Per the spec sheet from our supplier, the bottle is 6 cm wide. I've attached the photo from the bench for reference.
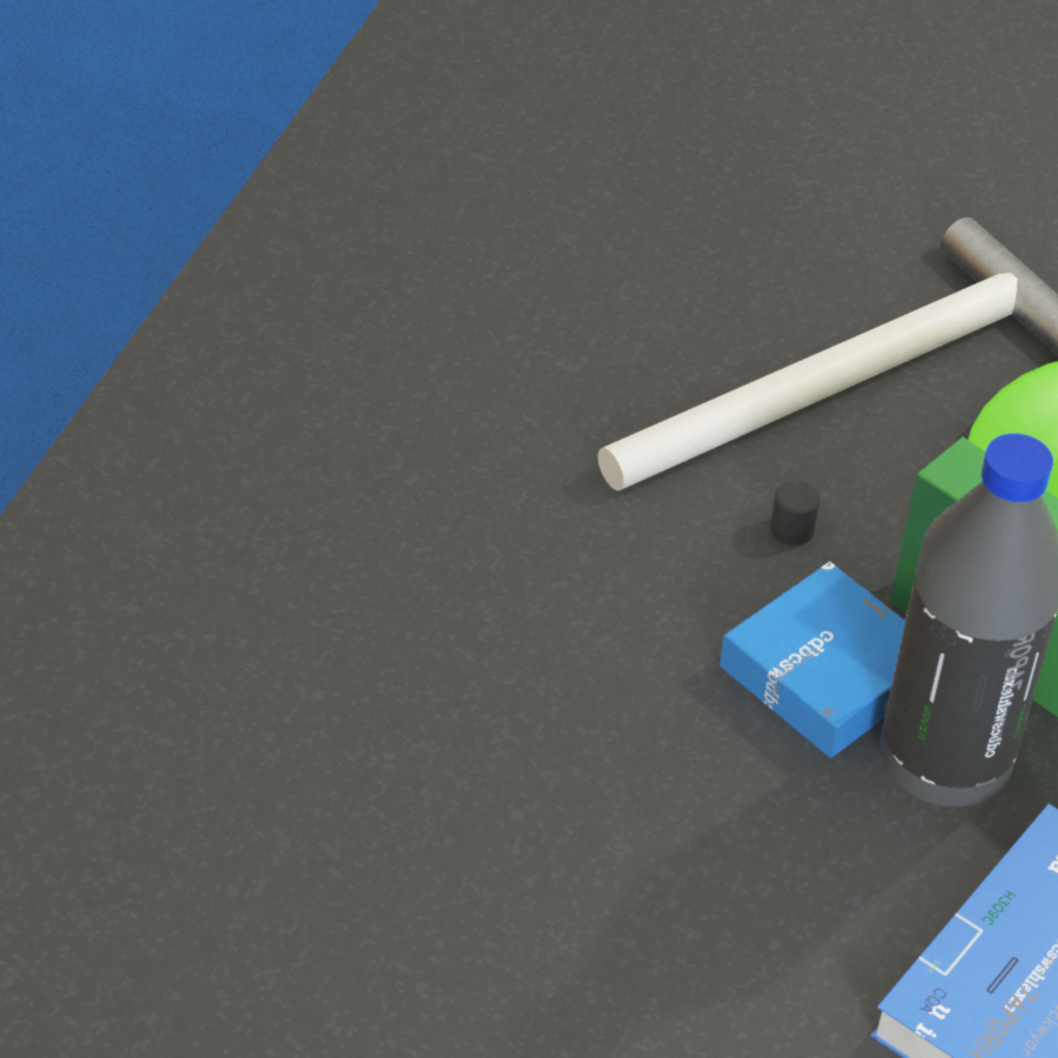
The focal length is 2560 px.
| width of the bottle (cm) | 6 |
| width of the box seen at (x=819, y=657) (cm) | 7 |
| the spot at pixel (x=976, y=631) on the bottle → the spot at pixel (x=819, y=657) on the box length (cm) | 12 |
